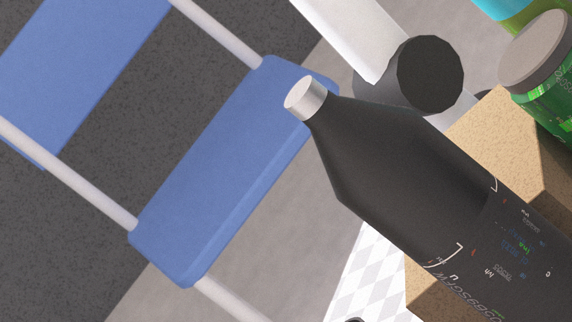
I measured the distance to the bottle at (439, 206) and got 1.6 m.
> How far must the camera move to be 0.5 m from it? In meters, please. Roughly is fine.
1.1
